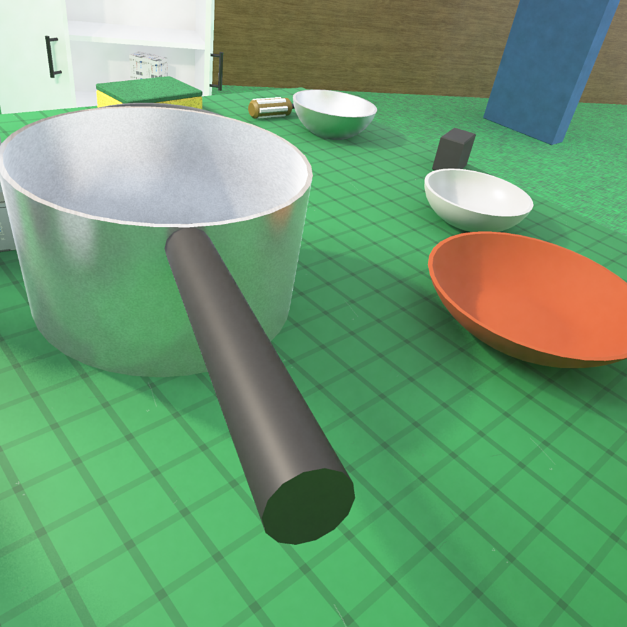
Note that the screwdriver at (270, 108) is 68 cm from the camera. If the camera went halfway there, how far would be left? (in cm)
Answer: 34 cm
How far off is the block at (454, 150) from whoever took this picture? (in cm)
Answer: 60.7 cm
